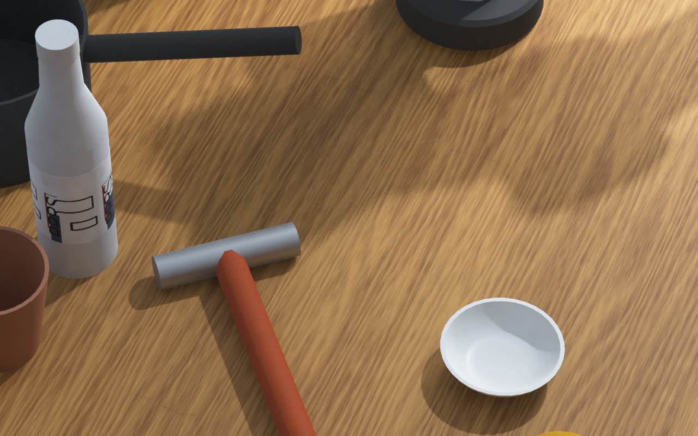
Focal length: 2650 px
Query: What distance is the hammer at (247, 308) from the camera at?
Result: Around 1.95 metres.
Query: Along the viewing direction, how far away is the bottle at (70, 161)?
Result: I'd say 1.9 metres.
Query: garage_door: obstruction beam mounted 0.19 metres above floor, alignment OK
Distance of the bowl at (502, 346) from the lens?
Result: It's 1.96 metres away.
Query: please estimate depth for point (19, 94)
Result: Close to 2.12 metres.
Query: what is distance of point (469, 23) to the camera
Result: It's about 2.14 metres away.
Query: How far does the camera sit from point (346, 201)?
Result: 2.06 metres or so.
